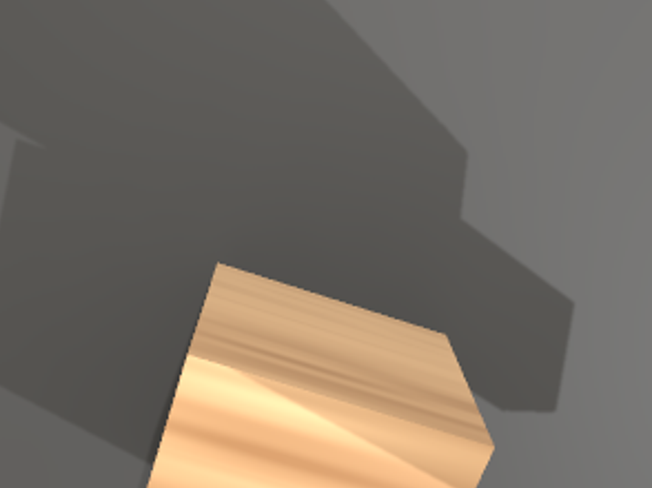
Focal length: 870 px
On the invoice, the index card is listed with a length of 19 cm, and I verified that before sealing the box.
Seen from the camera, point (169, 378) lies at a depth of 14.7 cm.
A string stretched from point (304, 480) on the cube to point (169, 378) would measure 4.7 cm.
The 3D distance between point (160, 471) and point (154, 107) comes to 5.8 cm.
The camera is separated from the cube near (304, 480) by 10.8 cm.
